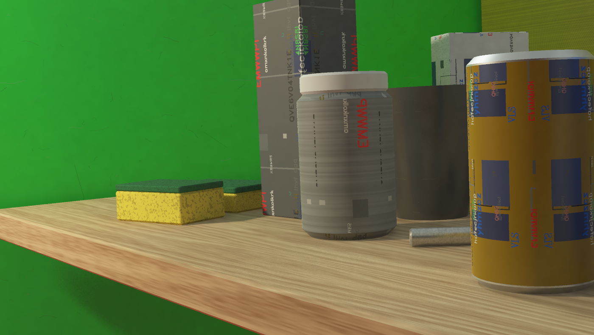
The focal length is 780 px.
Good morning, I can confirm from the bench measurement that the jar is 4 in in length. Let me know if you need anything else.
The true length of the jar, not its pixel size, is 4 in.
